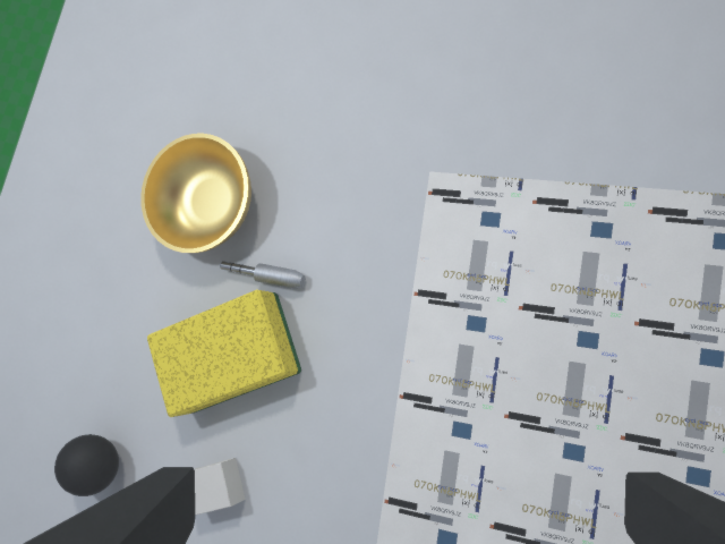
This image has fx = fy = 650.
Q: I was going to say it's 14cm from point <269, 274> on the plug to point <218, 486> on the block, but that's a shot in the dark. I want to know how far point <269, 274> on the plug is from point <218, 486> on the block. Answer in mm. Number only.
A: 146
